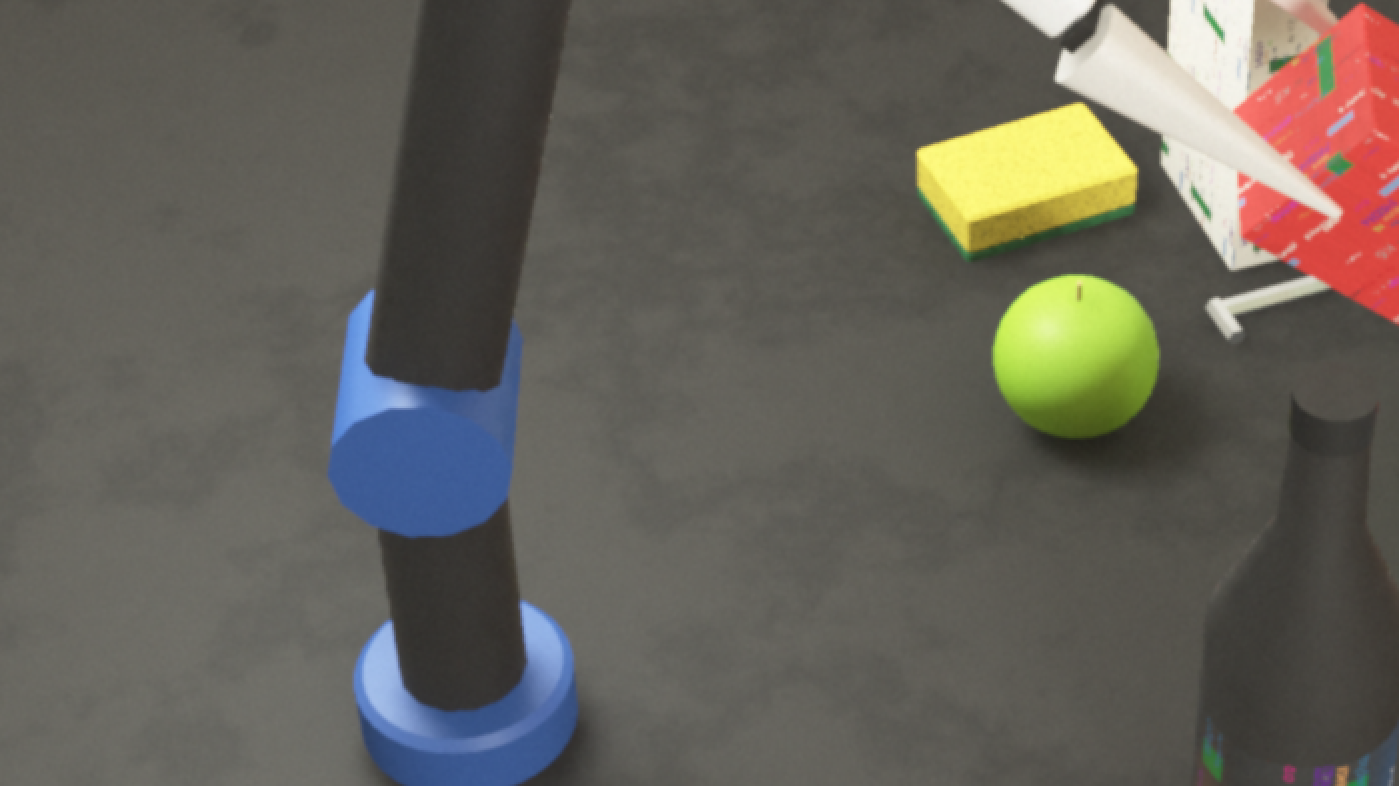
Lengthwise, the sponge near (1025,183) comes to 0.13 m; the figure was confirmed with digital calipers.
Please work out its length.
0.13 m
